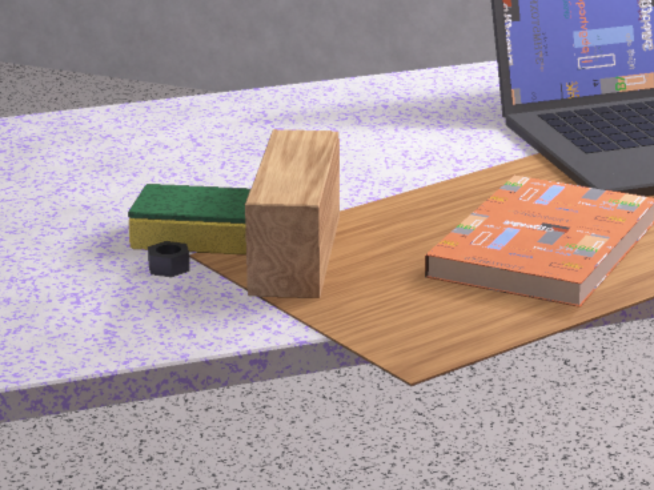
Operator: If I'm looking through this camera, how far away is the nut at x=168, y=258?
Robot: Looks like 1.57 m.
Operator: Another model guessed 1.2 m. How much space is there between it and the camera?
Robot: I'd say 1.57 m.
